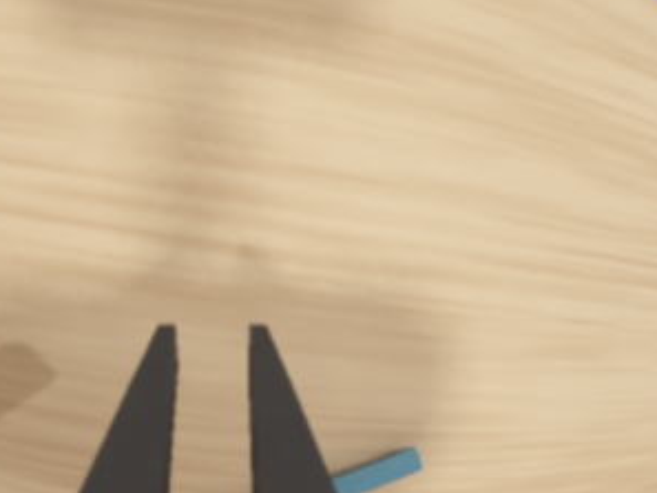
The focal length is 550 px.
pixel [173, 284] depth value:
131 millimeters
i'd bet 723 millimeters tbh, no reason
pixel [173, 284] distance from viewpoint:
131 millimeters
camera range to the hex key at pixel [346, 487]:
148 millimeters
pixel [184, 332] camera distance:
134 millimeters
